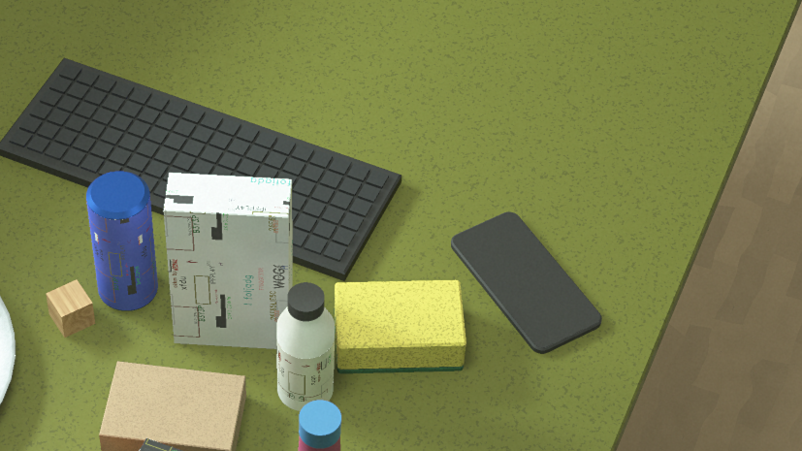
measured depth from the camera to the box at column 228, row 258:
160 cm
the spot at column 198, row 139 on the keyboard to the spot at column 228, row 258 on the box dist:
25 cm
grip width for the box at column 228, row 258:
10 cm
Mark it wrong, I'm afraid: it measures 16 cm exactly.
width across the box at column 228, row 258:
16 cm
